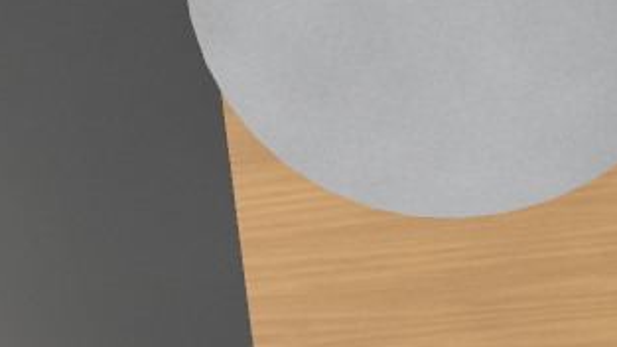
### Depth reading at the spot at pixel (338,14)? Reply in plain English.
Maybe 17.6 cm.

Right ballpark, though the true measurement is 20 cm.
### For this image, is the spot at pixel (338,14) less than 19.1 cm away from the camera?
Nope

